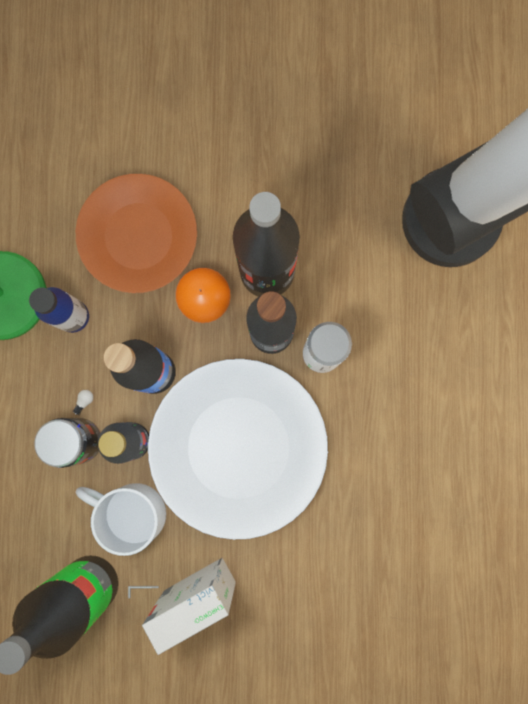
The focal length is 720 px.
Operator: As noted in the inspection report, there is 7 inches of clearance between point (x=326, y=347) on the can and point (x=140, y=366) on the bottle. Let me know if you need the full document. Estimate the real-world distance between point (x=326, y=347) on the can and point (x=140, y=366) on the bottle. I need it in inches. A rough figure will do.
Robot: 7
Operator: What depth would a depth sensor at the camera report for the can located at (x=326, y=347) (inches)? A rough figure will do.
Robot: 27
